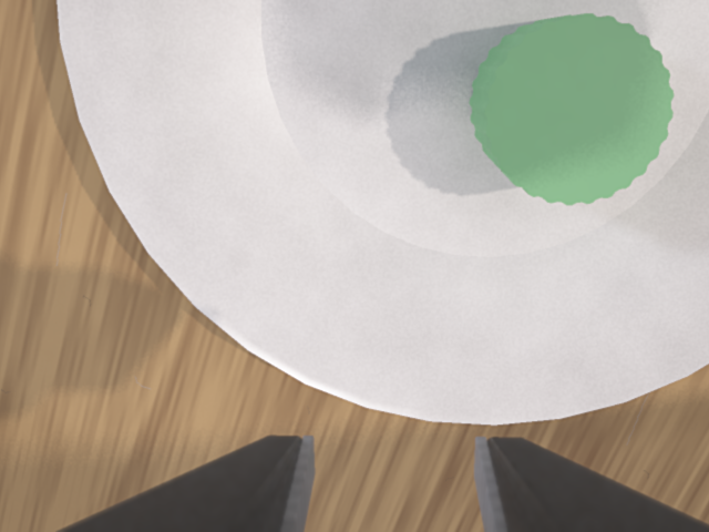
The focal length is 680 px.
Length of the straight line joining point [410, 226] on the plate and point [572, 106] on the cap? Just about 5.8 centimeters.
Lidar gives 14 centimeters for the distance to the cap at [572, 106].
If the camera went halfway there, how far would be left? That would be 7 centimeters.
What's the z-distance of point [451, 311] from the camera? It's 17.9 centimeters away.
